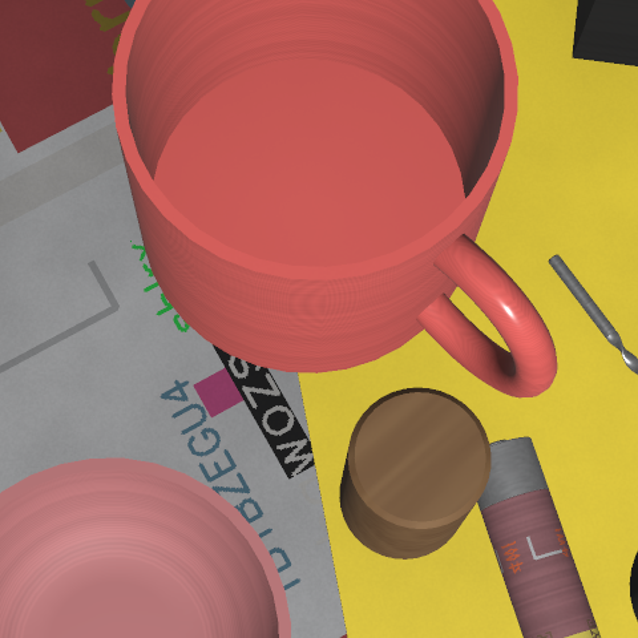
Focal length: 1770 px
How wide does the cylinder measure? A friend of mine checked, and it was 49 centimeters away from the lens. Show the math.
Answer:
Depth = 49.0 cm (given)
Endpoints: (347, 457), (482, 491)
Span in the image = sqrt((482 - 347)^2 + (491 - 457)^2) = 139 px
Real span = depth * span in the image / focal length = 49.0 * 139 / 1770 = 3.8 cm
